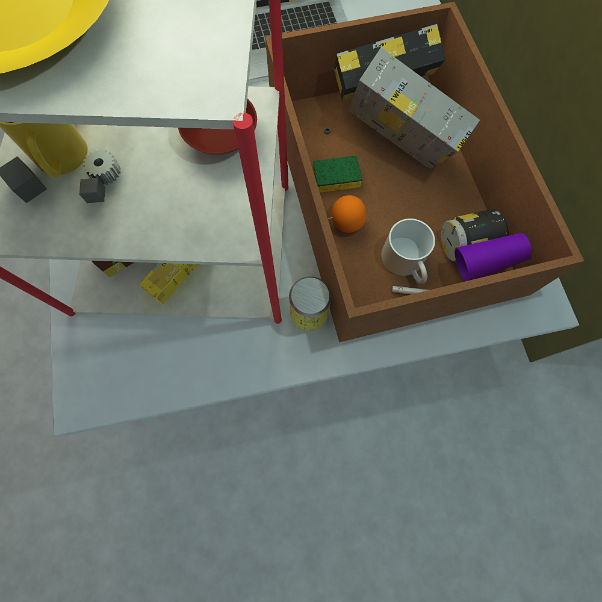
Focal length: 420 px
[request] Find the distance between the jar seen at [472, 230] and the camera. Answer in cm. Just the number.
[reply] 79.6
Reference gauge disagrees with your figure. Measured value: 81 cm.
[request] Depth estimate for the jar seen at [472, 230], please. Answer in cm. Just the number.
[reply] 81
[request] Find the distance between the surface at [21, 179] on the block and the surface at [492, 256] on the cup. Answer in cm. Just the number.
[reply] 75.3
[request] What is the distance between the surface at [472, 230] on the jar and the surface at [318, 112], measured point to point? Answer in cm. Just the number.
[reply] 46.7
